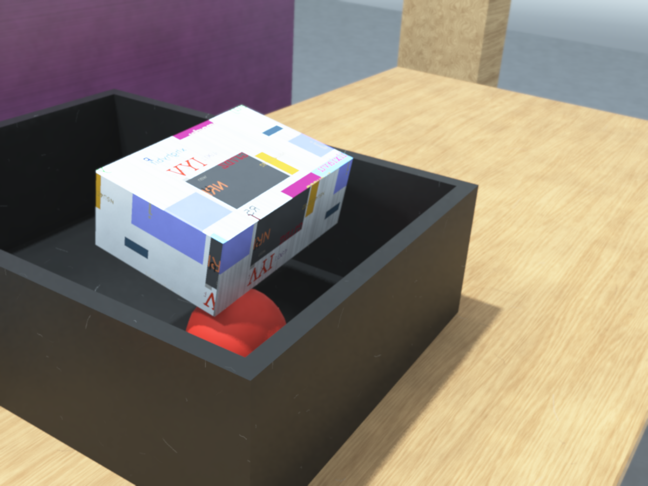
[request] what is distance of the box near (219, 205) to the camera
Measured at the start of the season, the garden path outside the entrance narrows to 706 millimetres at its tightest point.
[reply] Maybe 477 millimetres.
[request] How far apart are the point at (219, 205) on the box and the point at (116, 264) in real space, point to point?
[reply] I'd say 236 millimetres.
